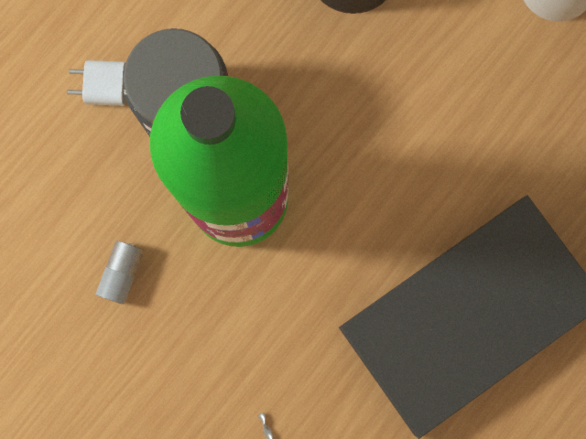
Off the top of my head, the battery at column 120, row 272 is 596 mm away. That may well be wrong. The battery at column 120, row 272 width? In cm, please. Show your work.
Distance ≈ 79.0 cm
Endpoints: (106, 266), (134, 277)
Apparent span = √((134 − 106)² + (277 − 266)²) = 30 px
Focal length ≈ 920 px
Real span = distance × apparent span ÷ focal length = 79.0 × 30 ÷ 920 = 2.6 cm
